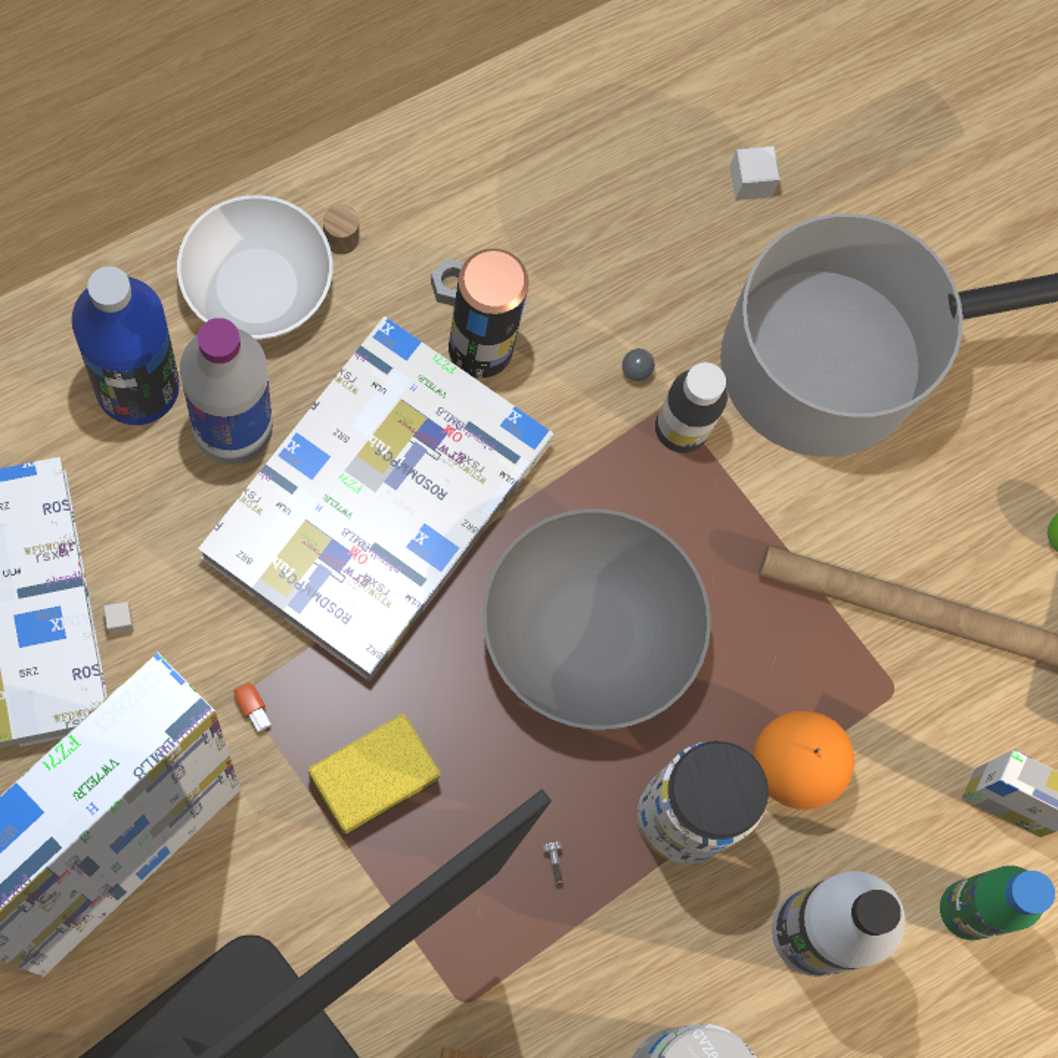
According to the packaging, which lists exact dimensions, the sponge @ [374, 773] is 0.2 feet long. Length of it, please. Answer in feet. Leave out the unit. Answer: 0.2
